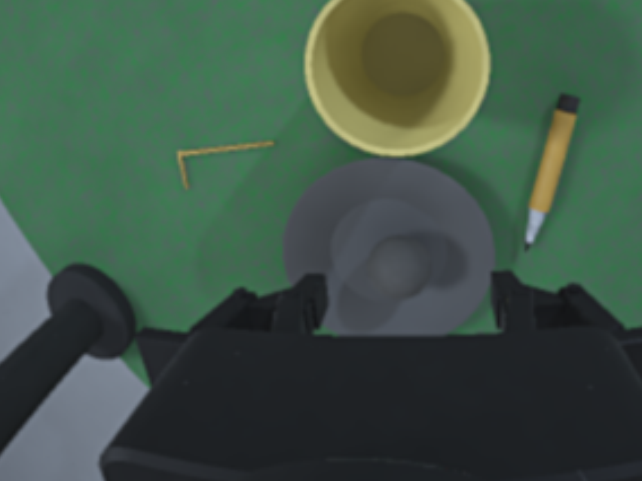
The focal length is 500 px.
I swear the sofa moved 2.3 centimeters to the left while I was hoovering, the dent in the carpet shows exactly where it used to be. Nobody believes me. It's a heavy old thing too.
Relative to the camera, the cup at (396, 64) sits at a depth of 29.6 centimeters.
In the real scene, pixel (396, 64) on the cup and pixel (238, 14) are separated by 11.2 centimeters, point to point.
